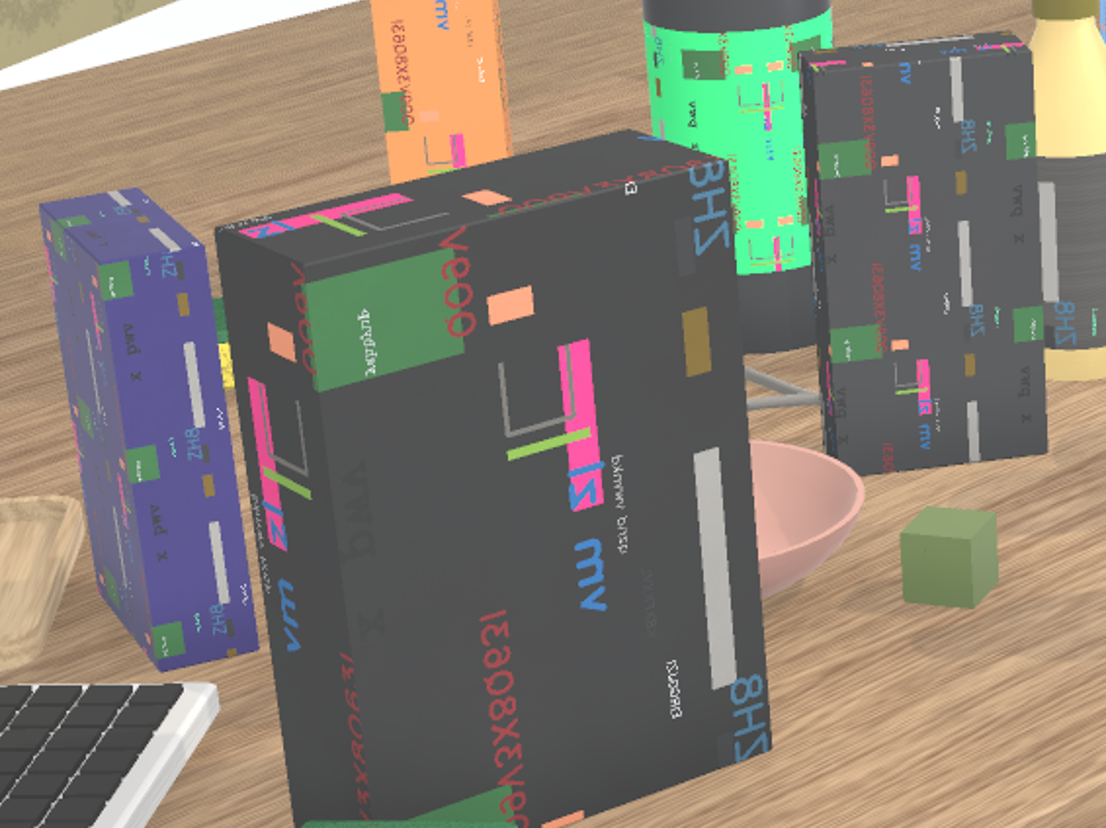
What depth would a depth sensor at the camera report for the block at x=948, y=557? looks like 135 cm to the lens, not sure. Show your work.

Real size ≈ 3.7 cm
Endpoints: (901, 557), (997, 557)
Apparent size = 997 − 901 = 96 px
Focal length ≈ 3460 px
Distance = focal length × real size / apparent size = 3460 × 3.7 / 96 = 133.4 cm
